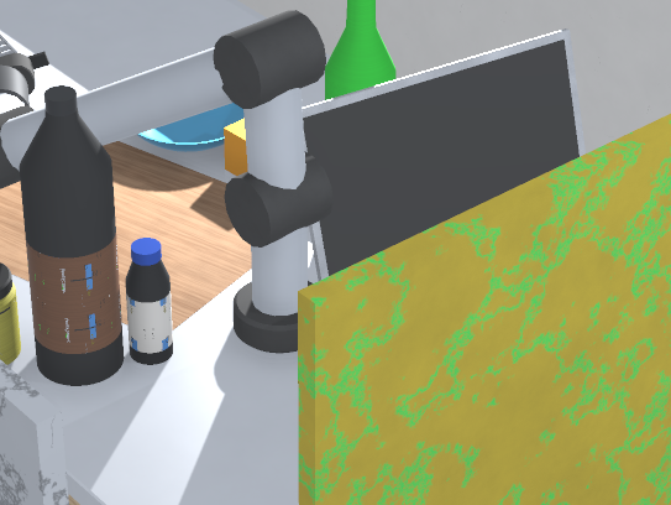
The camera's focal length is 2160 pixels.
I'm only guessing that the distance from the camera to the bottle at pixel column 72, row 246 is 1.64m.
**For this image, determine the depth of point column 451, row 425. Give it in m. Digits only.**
1.75

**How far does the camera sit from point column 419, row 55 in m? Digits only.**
2.71

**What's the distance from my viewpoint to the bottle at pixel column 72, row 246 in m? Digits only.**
2.06

